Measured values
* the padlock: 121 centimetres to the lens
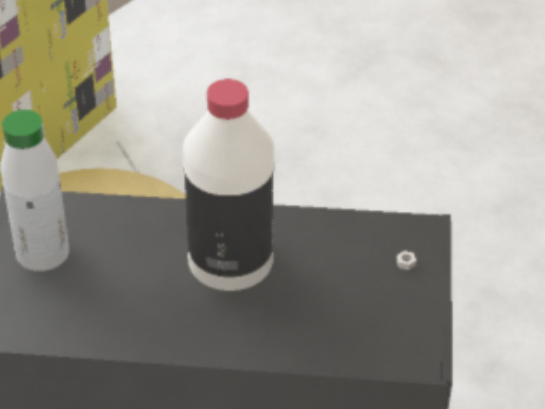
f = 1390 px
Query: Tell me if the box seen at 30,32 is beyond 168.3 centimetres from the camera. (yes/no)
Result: no
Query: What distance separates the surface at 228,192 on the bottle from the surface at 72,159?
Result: roughly 59.3 centimetres
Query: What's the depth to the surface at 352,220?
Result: roughly 113.7 centimetres
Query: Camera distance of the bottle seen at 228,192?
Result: roughly 100.6 centimetres
